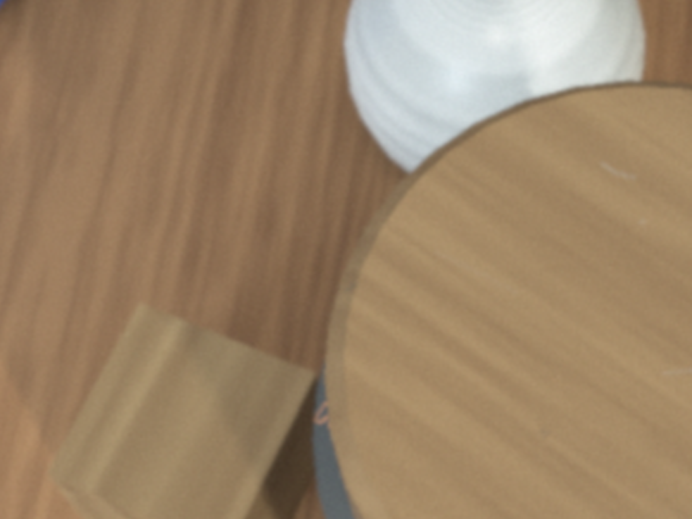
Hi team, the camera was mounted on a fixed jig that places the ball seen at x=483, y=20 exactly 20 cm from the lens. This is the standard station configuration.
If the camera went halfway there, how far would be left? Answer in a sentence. Going by the figure you gave, it's 10 cm.
